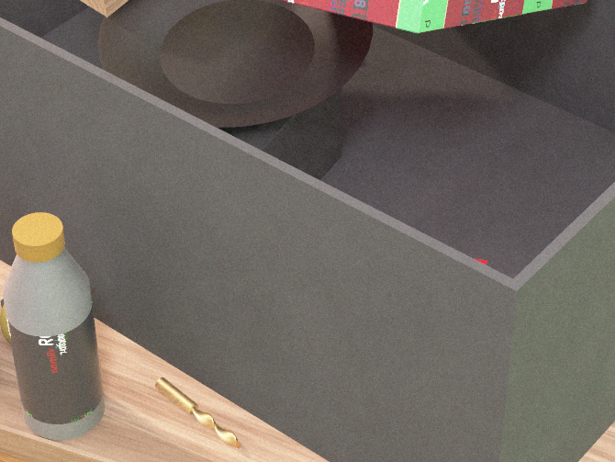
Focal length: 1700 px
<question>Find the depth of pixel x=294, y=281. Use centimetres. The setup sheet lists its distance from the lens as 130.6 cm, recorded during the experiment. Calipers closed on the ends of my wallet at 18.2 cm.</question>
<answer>130.6 centimeters.</answer>
